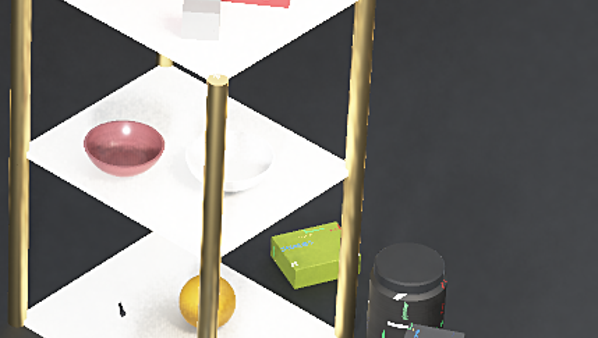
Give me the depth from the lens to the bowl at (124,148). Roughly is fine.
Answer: It's roughly 5.1 m from the lens.
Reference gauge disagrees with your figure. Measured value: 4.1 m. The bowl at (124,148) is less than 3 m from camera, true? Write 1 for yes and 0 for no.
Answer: 0
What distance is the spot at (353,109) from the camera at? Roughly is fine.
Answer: Depth: 4.1 m.
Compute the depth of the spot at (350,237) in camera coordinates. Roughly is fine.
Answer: 4.1 m.
